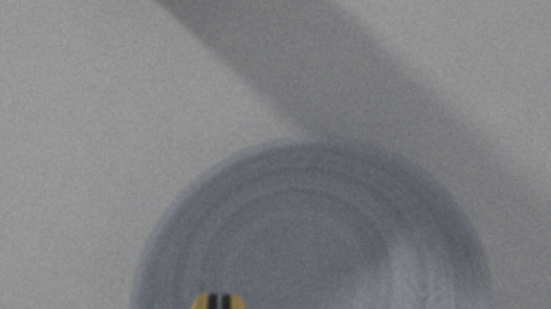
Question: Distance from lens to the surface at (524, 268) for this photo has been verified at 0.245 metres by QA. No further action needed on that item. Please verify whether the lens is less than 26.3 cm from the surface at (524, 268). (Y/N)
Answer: Y

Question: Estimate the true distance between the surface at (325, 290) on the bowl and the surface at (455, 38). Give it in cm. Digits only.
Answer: 10.8

